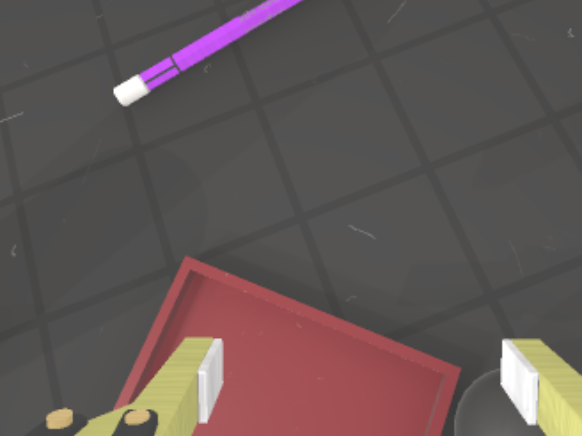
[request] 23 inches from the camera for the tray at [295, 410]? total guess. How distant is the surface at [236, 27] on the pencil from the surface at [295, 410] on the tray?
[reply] About 7 inches.
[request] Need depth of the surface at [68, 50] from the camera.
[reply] About 10 inches.
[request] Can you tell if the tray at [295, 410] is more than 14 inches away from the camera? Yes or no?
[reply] No.
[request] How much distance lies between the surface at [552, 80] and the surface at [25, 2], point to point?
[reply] About 10 inches.
